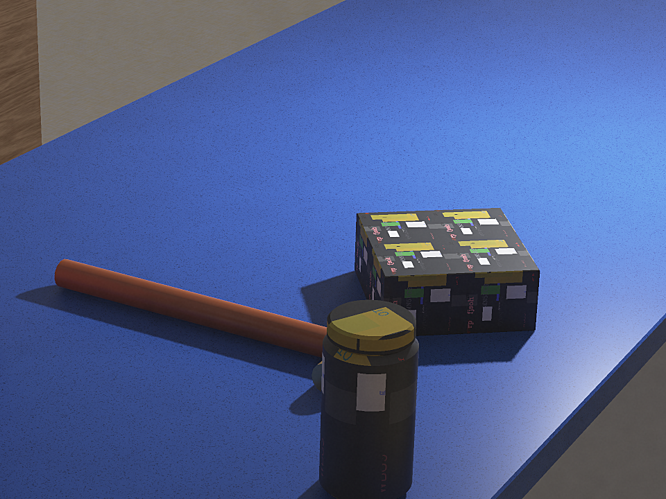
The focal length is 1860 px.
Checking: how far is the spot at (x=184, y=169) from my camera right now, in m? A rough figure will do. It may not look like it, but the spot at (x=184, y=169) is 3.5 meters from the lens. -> According to the information above, 3.5 meters.
